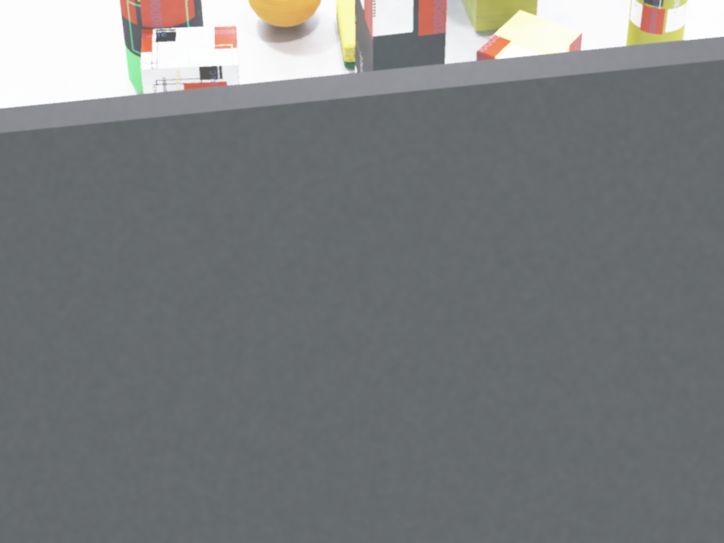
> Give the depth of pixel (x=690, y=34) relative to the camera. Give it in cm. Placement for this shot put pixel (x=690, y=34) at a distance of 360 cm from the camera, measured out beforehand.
360 cm
